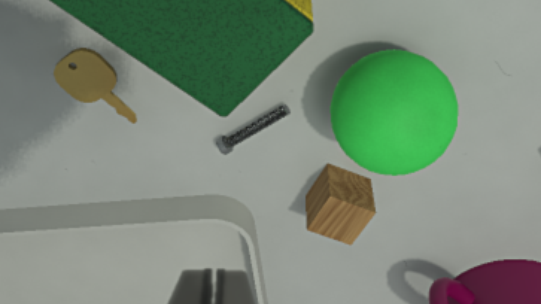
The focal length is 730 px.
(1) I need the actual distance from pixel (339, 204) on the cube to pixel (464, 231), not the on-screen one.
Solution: 0.091 meters
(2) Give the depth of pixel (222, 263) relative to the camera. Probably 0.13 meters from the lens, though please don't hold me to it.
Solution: 0.43 meters
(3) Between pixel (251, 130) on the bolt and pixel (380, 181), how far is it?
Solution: 0.079 meters
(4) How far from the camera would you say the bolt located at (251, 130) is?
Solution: 0.364 meters
